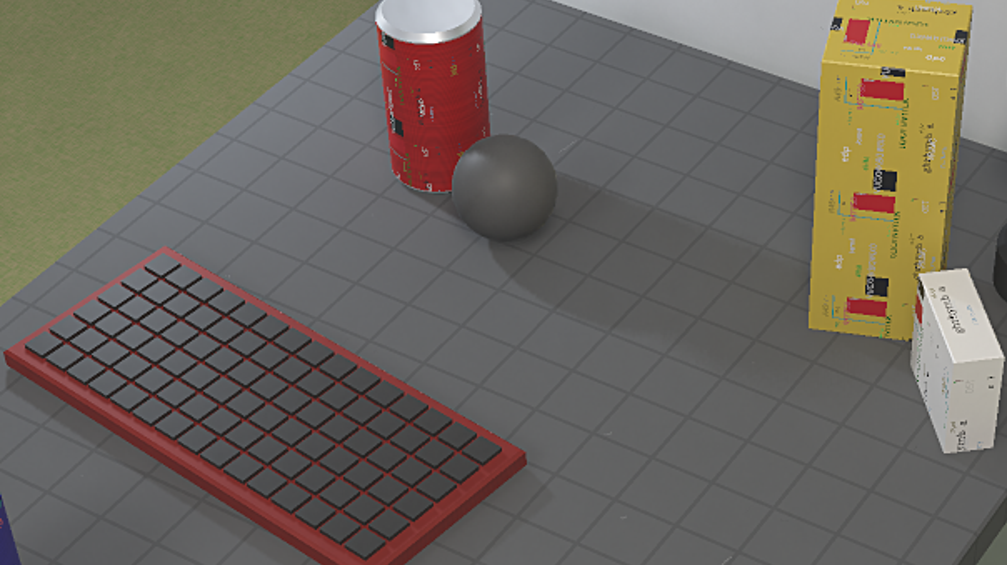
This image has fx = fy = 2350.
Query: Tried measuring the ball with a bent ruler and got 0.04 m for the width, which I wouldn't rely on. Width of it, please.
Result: Approximately 0.06 m
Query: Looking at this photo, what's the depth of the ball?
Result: Approximately 1.44 m
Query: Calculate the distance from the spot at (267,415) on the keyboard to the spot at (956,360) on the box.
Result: Approximately 0.39 m
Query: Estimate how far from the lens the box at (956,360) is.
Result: Approximately 1.3 m
